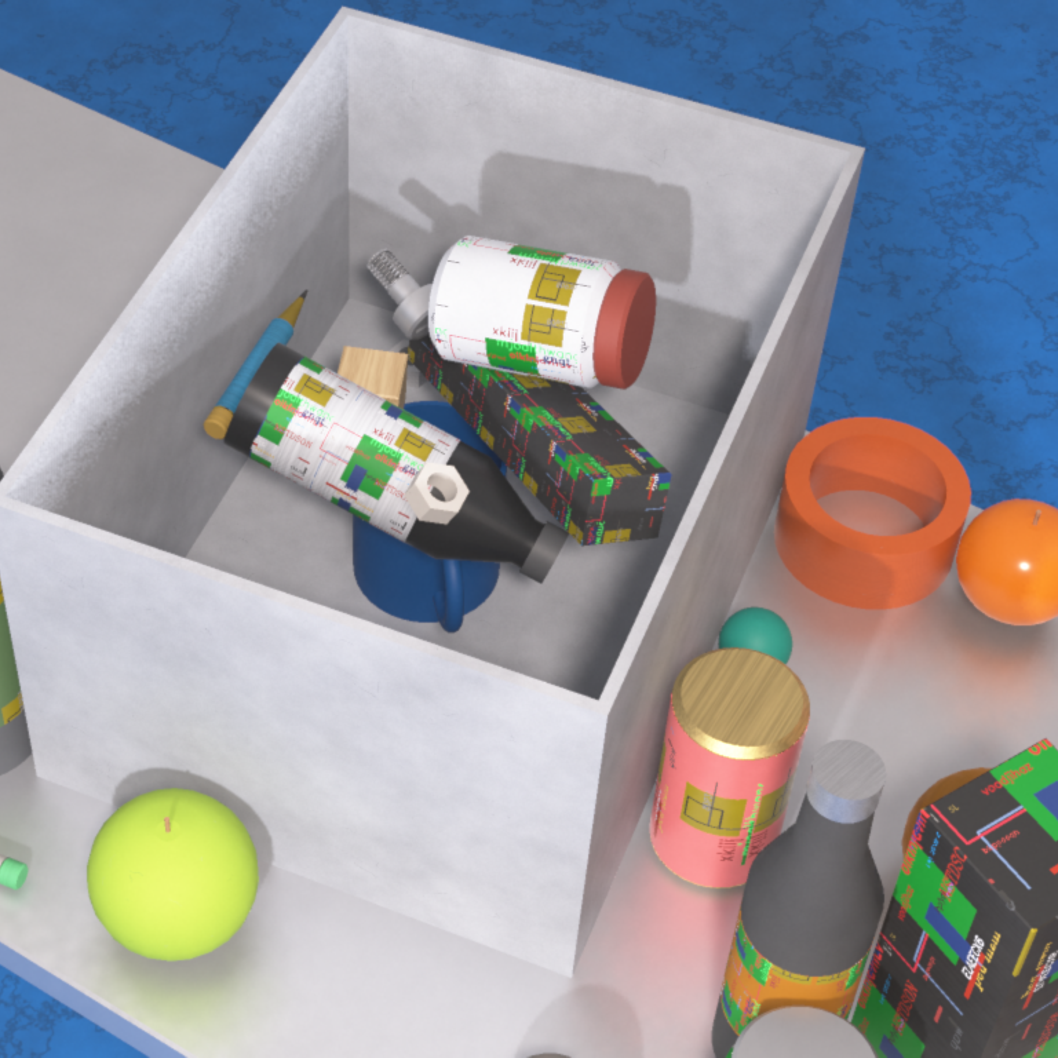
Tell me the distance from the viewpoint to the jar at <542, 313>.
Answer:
Approximately 118.4cm
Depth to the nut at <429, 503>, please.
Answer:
Approximately 114.4cm
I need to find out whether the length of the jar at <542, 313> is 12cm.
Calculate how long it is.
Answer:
Approximately 11.6cm
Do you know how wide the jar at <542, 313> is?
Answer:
Approximately 6.5cm
